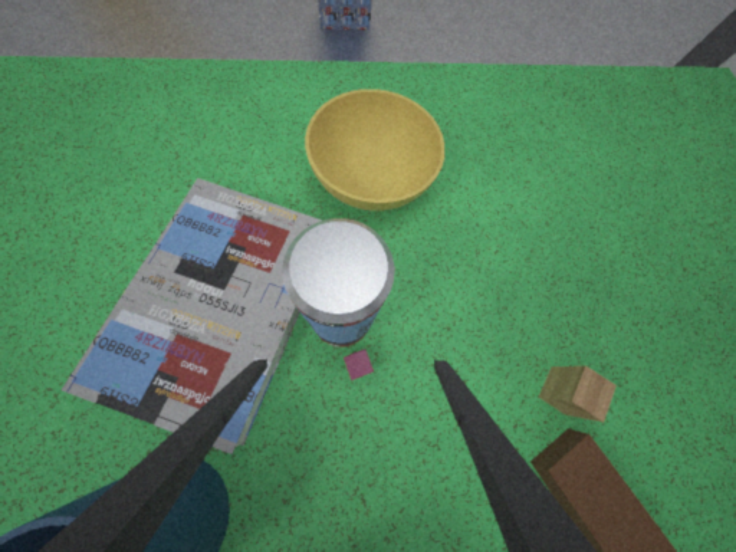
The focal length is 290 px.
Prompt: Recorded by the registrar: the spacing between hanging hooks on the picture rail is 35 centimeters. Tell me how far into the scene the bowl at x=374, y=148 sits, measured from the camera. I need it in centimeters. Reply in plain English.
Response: 31.6 centimeters, roughly.

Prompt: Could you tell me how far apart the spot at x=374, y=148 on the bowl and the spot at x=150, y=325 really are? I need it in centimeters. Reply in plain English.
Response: Roughly 26.4 centimeters in a straight line.

